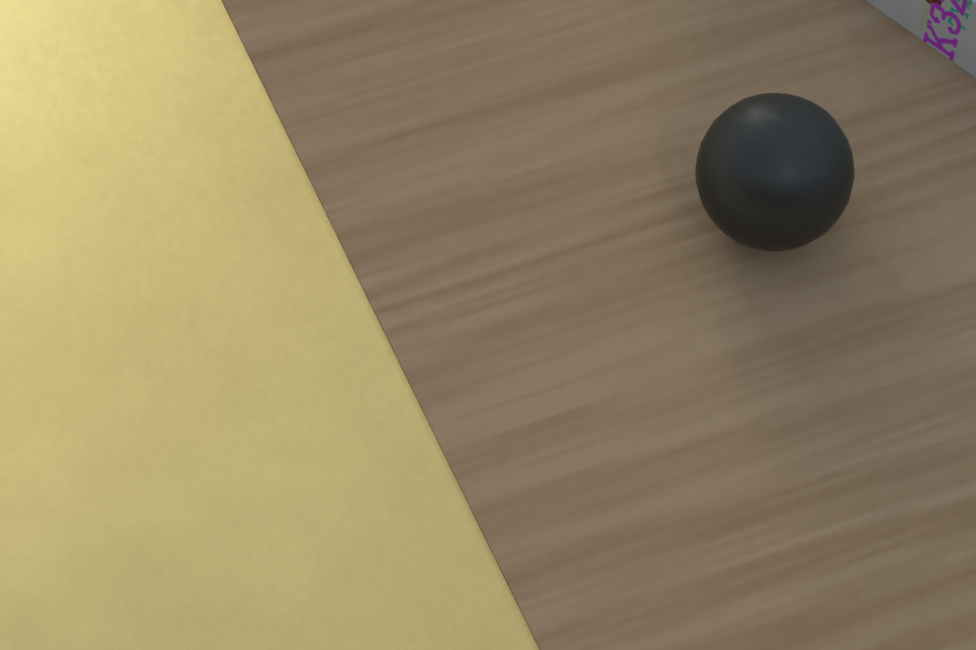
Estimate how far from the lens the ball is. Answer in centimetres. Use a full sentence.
The z-distance from the camera to the ball is 77 cm.
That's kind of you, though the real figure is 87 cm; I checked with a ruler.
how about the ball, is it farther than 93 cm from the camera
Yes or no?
No.
